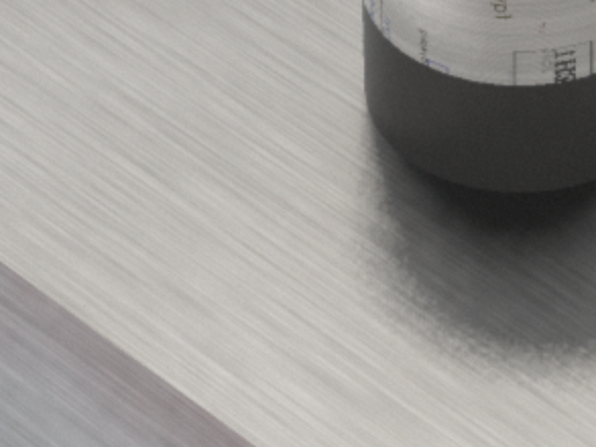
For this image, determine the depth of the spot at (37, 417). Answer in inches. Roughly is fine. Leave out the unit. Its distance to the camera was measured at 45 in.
45
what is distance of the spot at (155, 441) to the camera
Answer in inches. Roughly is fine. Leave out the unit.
43
